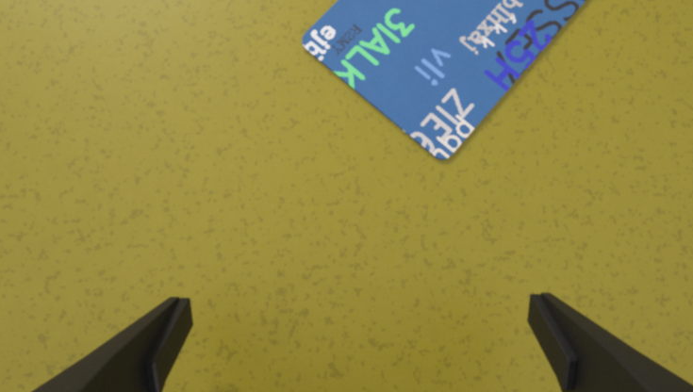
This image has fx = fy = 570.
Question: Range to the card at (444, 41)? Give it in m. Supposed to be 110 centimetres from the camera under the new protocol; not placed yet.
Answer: Roughly 0.164 m

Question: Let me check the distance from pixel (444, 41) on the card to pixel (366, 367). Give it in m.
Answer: Roughly 0.093 m

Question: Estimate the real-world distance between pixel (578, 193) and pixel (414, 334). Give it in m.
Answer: Roughly 0.06 m

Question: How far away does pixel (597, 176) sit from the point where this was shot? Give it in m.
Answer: Roughly 0.158 m

